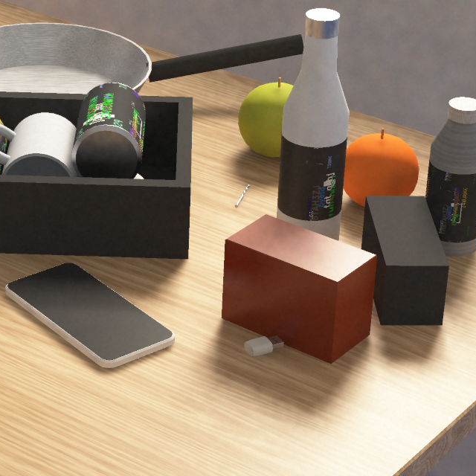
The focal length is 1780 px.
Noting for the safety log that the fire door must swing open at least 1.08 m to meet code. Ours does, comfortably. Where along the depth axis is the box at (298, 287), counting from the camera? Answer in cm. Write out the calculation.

True span ≈ 13.4 cm
Endpoints: (224, 261), (371, 316)
Apparent span = √((371 - 224)² + (316 - 261)²) = 157 px
Distance = focal length · true span / apparent span = 1780 · 13.4 / 157 = 151.9 cm
